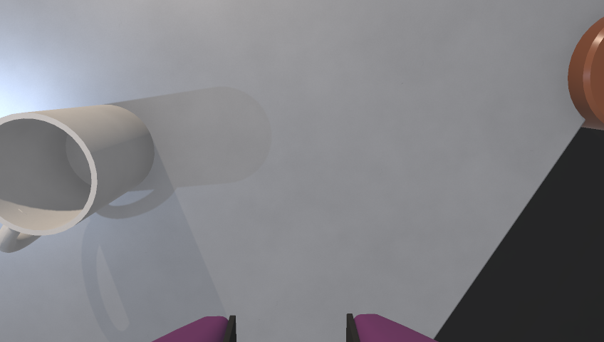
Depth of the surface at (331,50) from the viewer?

30.9 cm

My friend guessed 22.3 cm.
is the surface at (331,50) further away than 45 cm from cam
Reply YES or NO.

NO

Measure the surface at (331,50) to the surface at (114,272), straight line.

24 cm

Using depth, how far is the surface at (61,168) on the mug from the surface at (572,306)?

138.7 cm

